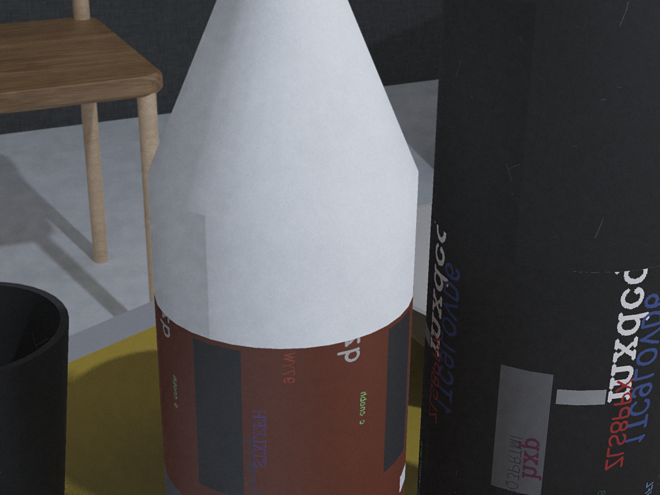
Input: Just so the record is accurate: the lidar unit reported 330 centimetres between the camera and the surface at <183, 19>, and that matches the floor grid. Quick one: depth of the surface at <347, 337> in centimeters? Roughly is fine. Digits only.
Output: 35
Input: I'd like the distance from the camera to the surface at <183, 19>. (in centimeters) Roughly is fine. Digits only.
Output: 330
